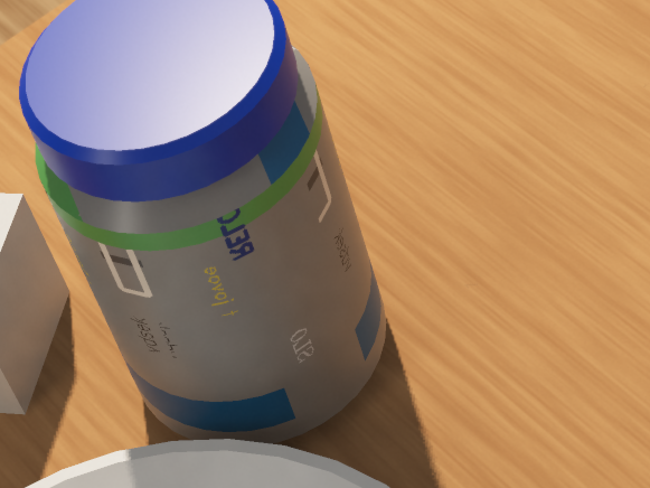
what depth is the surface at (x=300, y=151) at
42.1 centimeters
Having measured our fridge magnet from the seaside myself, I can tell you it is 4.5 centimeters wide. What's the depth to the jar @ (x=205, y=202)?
41.3 centimeters
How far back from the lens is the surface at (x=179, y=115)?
40.6 centimeters
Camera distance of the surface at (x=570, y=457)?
45.9 centimeters
